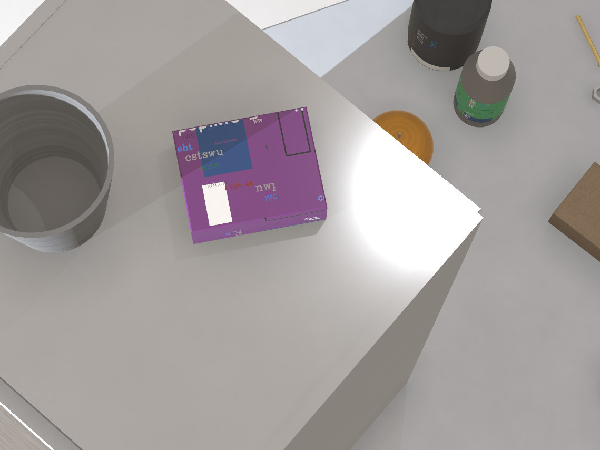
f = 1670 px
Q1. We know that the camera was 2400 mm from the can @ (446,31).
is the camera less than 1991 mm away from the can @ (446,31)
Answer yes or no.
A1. No.

